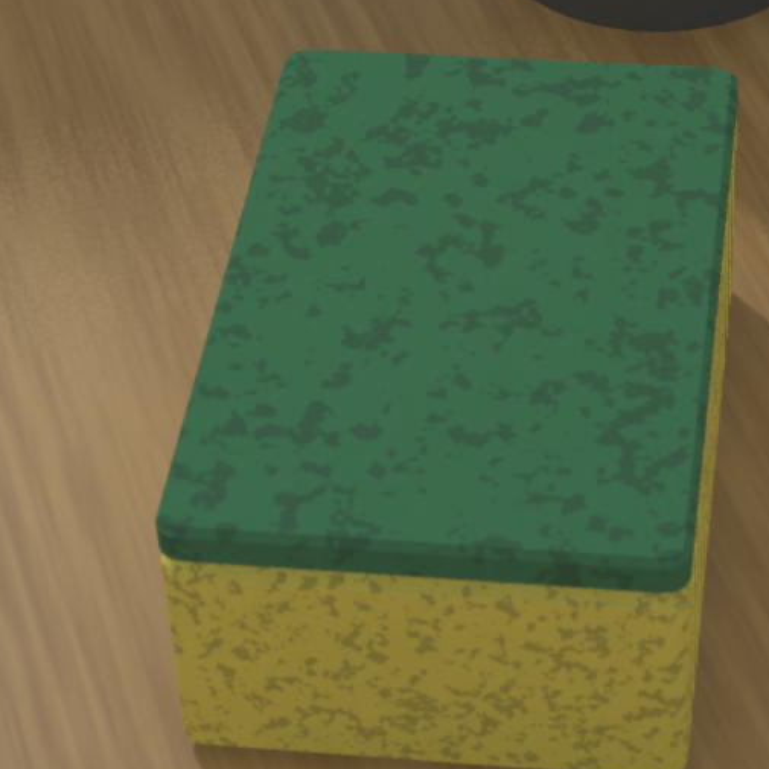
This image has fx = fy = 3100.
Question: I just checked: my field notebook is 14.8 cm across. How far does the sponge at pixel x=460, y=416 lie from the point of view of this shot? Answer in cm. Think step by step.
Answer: True span ≈ 6.6 cm
Opposite edges: (194, 386), (717, 425)
Span in pixels = sqrt((717 - 194)^2 + (425 - 386)^2) = 524 px
Distance = focal length * true span / span in pixels = 3100 * 6.6 / 524 = 39.0 cm
